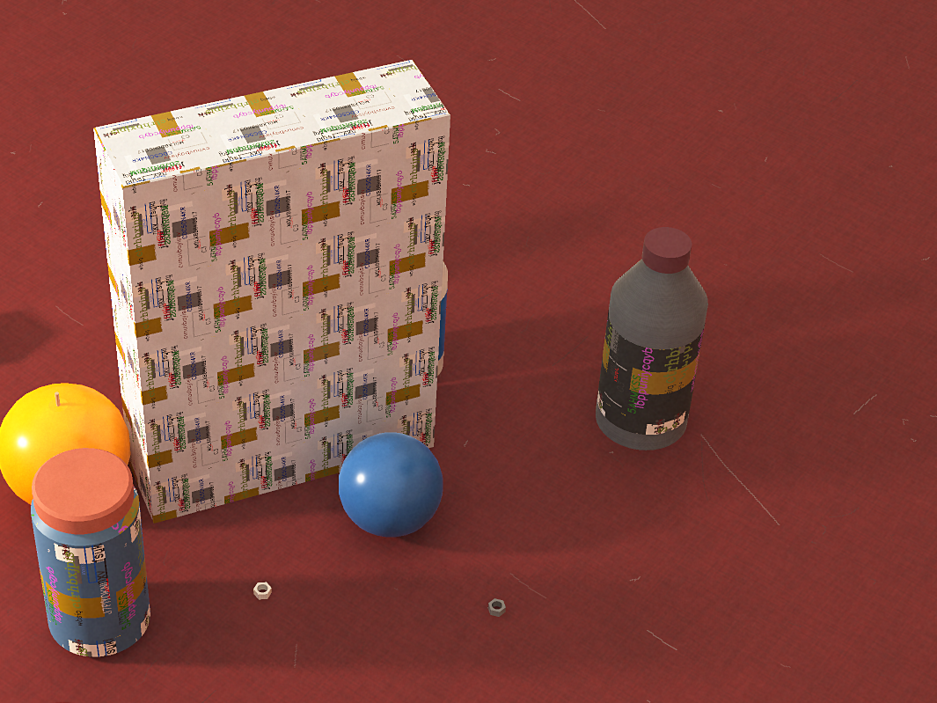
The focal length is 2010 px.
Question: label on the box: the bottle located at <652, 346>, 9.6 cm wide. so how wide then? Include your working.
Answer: Physical size = 9.6 cm (given)
Answer: 9.6 cm
